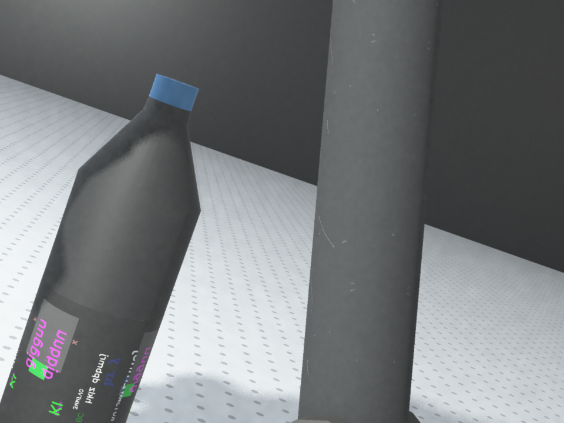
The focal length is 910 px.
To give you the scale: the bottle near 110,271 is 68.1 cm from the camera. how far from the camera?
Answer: 68.1 cm.
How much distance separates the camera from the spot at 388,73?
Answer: 41.4 cm.
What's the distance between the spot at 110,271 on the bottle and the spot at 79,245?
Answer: 3.1 cm.
